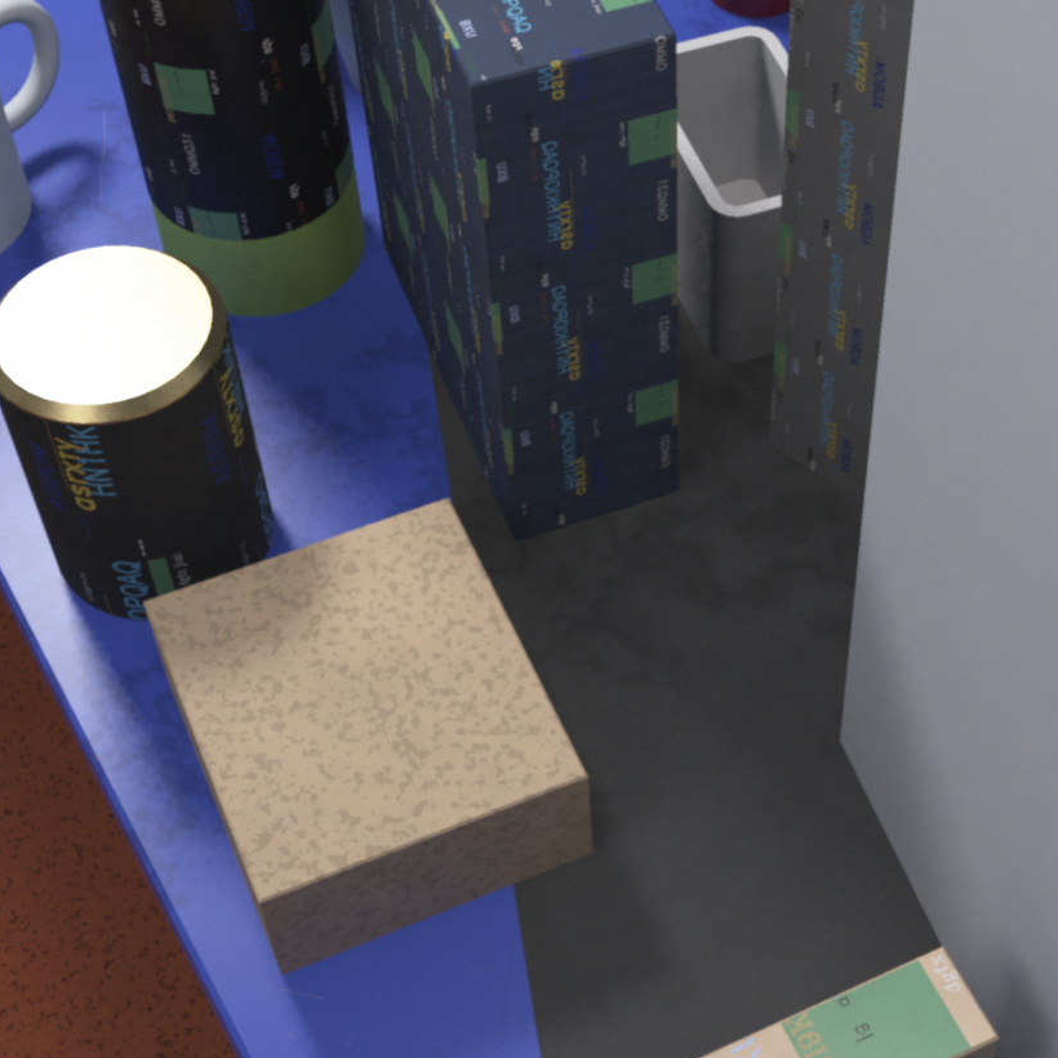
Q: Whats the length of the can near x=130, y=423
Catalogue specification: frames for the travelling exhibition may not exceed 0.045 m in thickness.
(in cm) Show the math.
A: Depth ≈ 73.2 cm
Endpoints: (74, 253), (194, 583)
Span in the image = sqrt((194 - 74)^2 + (583 - 253)^2) = 351 px
Focal length ≈ 2270 px
True span = depth * span in the image / focal length = 73.2 * 351 / 2270 = 11.3 cm
